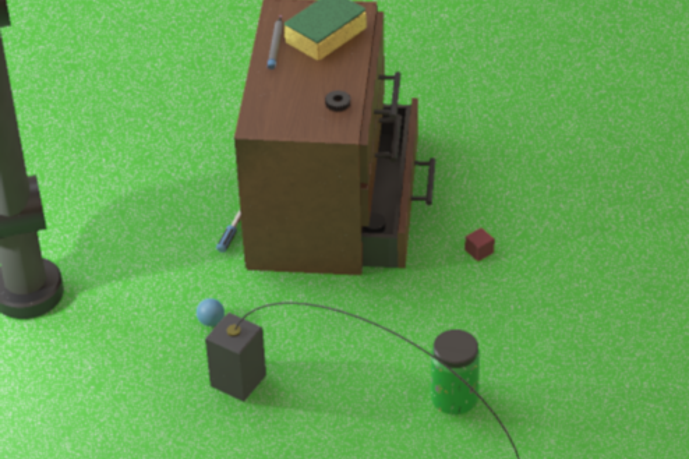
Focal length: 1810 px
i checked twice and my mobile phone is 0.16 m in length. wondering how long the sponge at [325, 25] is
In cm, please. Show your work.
Distance from the camera ≈ 284.2 cm
Edge pixels: (294, 46), (357, 4)
Span in pixels = √((357 - 294)² + (46 - 4)²) = 76 px
Real span = distance from the camera · span in pixels / focal length = 284.2 · 76 / 1810 = 11.9 cm
